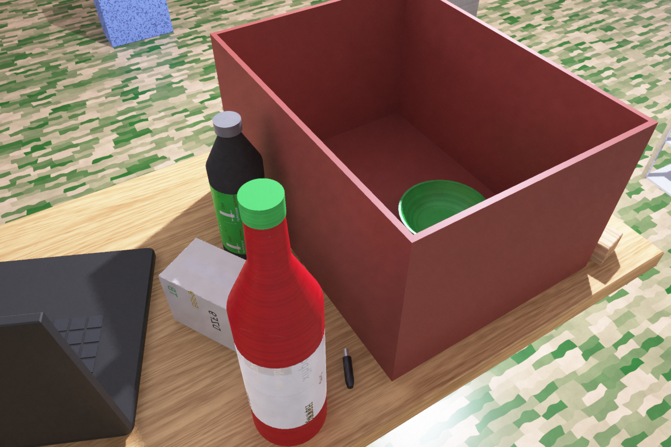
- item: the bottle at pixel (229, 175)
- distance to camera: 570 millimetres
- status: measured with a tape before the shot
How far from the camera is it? 570 millimetres
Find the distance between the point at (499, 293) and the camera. 564 millimetres
